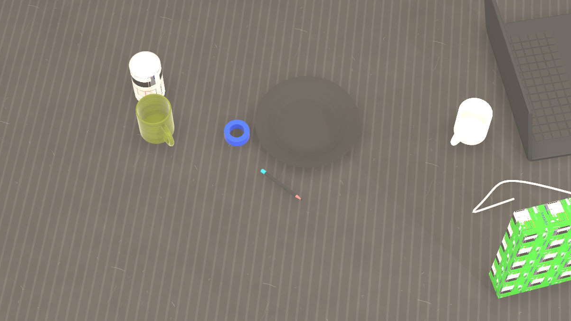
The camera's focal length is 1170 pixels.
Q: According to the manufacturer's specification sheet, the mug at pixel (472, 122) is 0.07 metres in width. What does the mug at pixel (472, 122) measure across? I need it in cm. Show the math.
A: True size ≈ 7.0 cm (as stated)
So the width is 7.0 cm.
